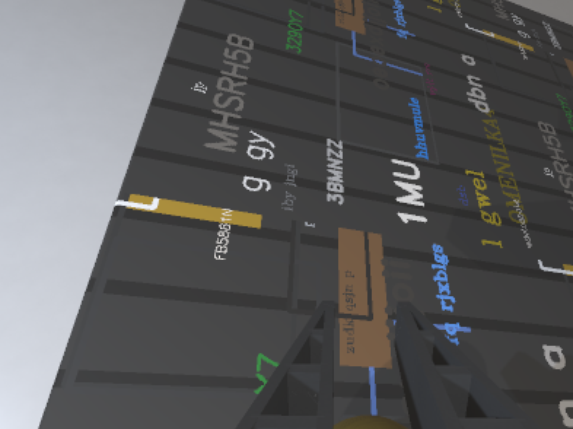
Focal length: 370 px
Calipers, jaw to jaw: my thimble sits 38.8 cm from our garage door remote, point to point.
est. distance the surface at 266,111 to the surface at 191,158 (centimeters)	8
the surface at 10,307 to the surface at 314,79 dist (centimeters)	87
